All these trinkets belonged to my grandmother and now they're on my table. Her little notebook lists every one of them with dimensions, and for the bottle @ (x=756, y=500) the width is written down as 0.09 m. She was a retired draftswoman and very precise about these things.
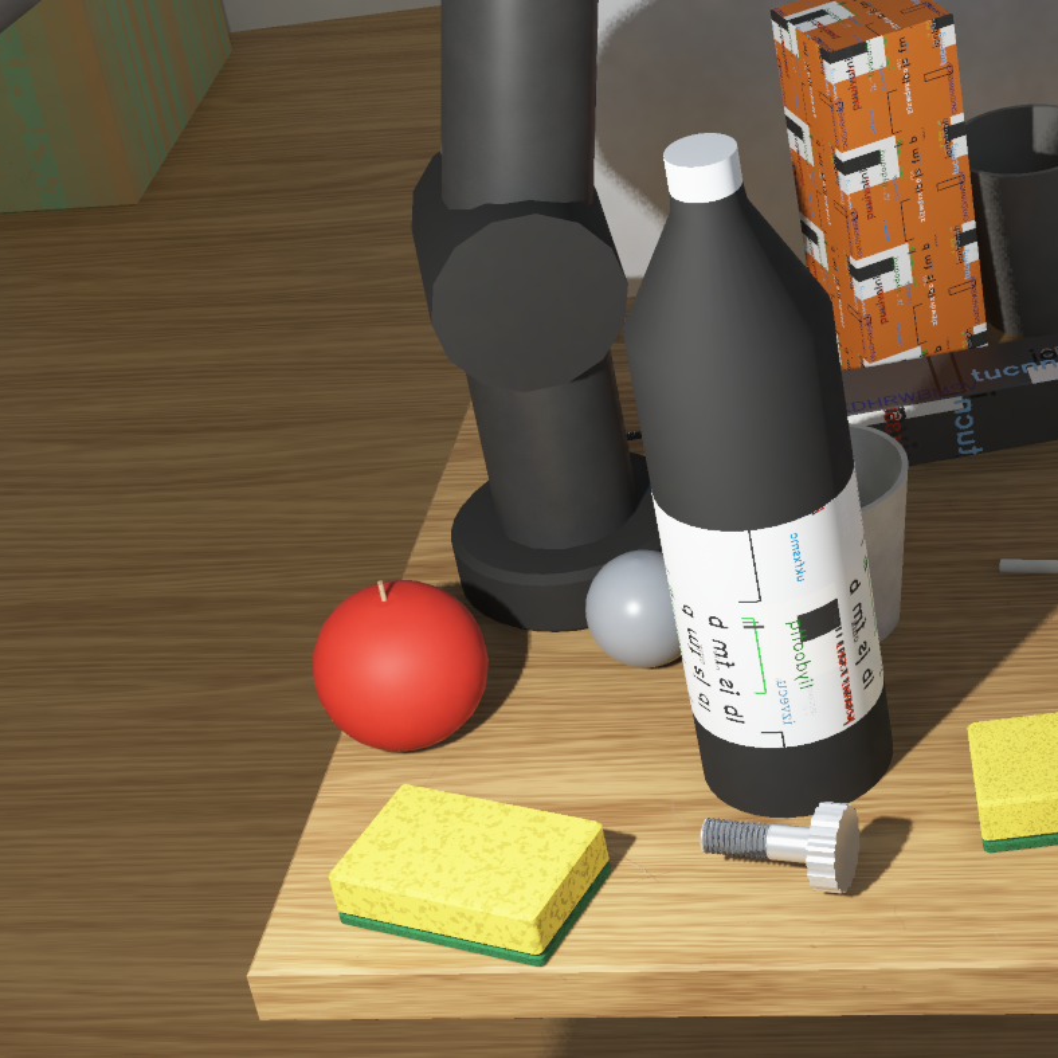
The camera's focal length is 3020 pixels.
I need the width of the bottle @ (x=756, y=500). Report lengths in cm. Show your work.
Actual size ≈ 9.0 cm, as given
No estimate is needed, so the answer is 9.0 cm.
